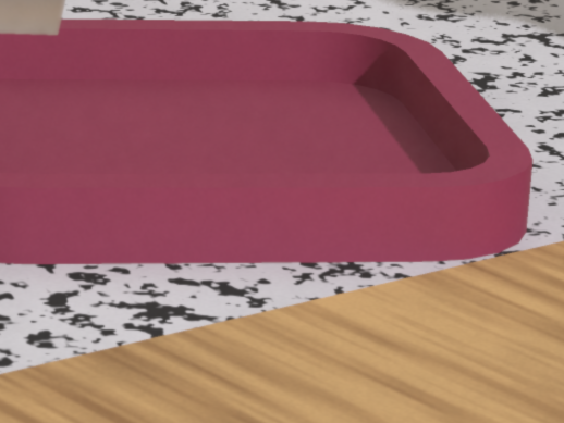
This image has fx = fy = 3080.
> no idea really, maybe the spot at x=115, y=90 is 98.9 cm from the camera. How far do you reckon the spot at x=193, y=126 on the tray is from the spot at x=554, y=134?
About 7.2 cm
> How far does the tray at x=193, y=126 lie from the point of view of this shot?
About 57.6 cm
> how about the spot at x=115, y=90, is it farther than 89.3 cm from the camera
No
